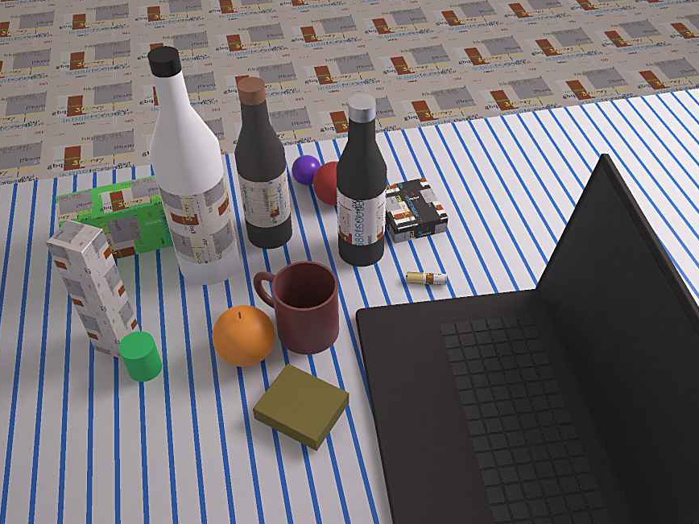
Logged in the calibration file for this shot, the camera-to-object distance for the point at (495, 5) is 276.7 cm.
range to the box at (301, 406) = 76.8 cm.
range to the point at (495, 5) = 276.7 cm.
